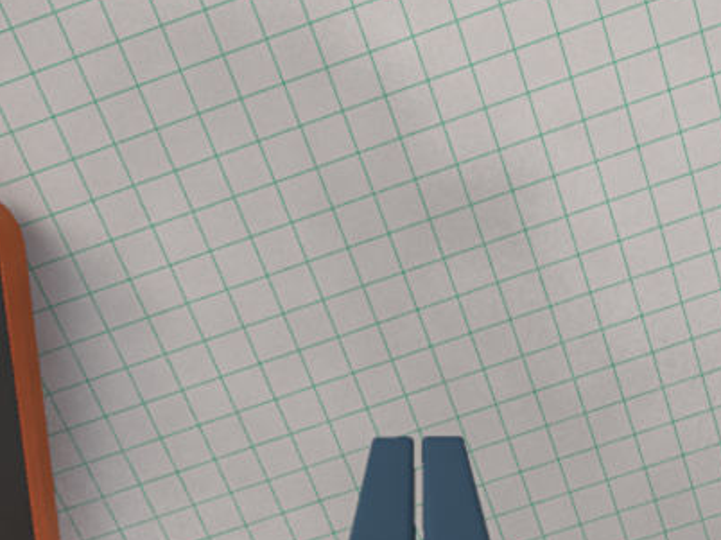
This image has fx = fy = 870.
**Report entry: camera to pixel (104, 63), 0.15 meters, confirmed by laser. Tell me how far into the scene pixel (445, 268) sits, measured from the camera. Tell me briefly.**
The distance between the lens and pixel (445, 268) is 0.16 meters.

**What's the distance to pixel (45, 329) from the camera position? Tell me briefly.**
Pixel (45, 329) is at a depth of 0.166 meters.

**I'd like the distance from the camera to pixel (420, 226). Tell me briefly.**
Relative to the camera, pixel (420, 226) sits at a depth of 0.158 meters.

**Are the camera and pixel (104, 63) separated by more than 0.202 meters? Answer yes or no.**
No.

